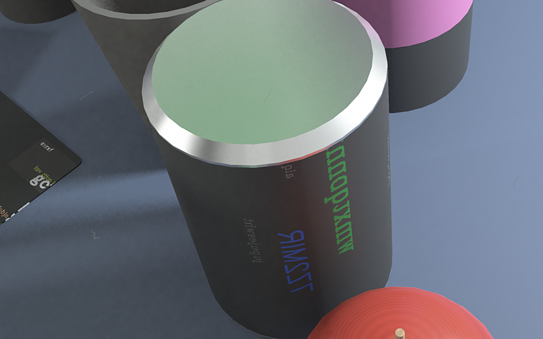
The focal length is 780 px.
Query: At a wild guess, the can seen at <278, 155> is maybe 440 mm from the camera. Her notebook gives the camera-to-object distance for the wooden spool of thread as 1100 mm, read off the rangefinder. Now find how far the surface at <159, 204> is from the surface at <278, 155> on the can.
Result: About 144 mm
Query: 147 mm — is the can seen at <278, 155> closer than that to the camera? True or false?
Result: False
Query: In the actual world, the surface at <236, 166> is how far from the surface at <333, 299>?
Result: About 81 mm
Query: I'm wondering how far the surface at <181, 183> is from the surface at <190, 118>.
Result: About 25 mm
